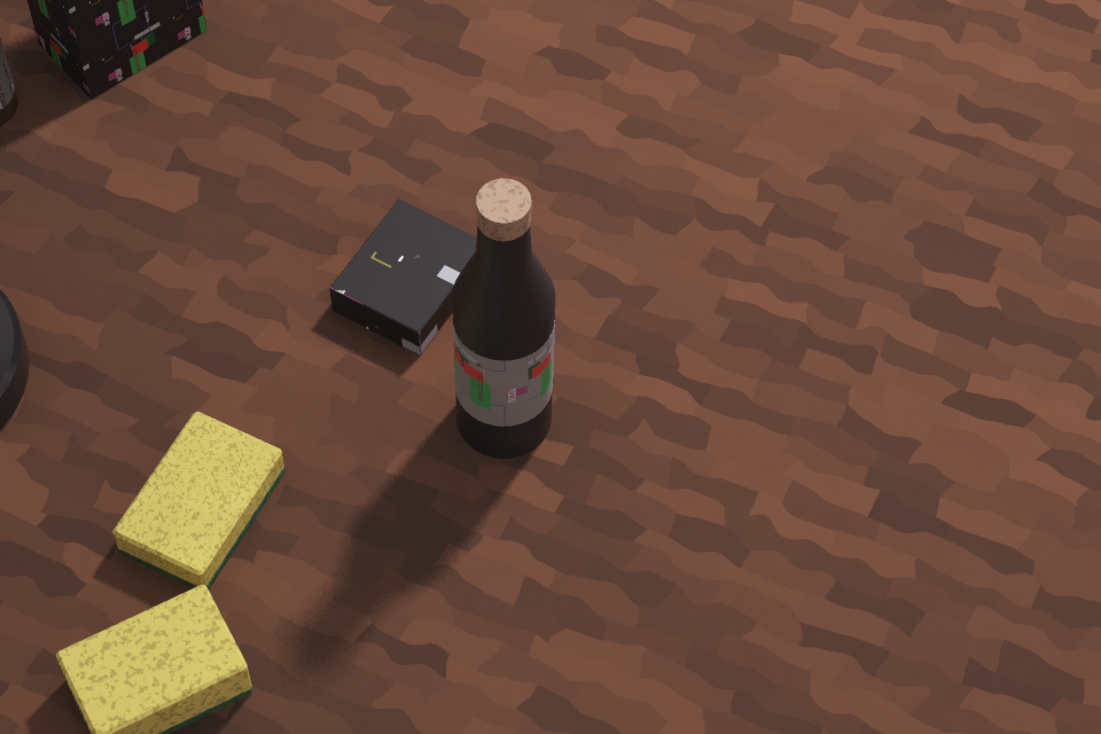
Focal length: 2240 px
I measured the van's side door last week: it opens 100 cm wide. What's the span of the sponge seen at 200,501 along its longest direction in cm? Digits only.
10
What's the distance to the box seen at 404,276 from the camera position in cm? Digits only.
143
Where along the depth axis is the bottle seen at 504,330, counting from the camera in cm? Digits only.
128
